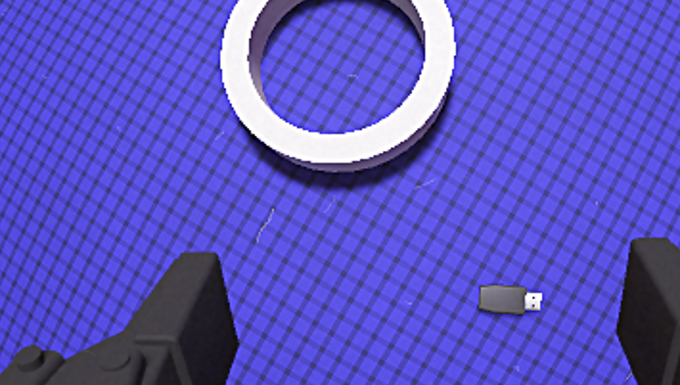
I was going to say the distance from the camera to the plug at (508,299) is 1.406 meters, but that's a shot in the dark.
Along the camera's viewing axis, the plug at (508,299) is 0.26 meters out.
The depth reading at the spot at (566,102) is 0.272 meters.
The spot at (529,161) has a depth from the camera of 0.27 meters.
